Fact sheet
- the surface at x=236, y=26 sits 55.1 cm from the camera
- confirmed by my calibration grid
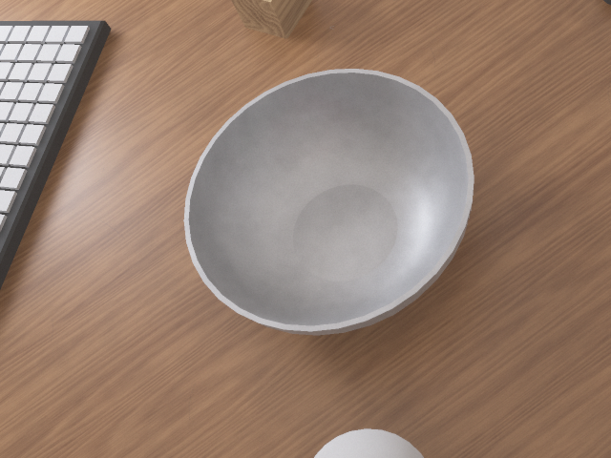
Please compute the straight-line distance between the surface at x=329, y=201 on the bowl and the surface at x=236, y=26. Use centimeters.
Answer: approximately 17.3 cm
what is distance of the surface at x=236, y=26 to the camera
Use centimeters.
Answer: 55.1 cm
